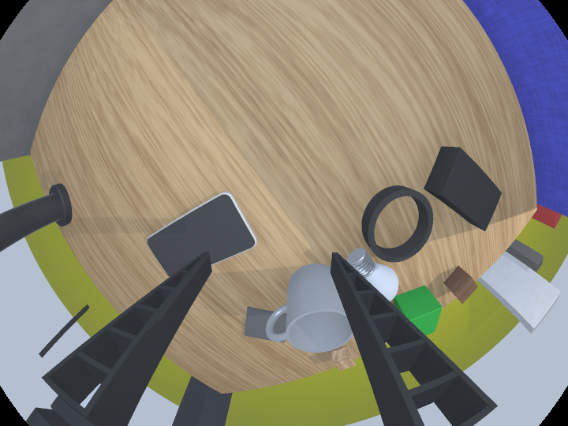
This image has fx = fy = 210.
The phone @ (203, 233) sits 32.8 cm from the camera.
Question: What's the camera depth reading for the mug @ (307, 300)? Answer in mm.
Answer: 263 mm

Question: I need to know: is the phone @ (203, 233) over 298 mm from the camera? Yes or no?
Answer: Yes

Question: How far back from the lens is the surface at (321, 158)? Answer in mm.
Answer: 296 mm

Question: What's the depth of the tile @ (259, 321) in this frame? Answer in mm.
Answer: 390 mm

